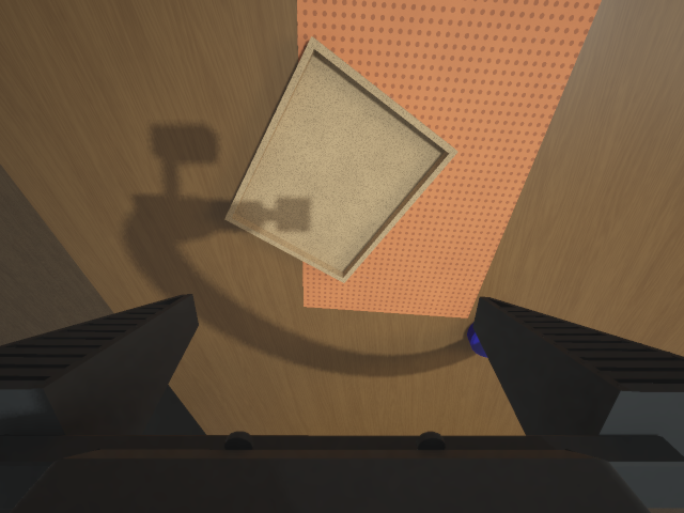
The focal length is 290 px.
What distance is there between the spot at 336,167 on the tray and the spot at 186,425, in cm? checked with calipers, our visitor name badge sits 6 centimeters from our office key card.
149.4 centimeters
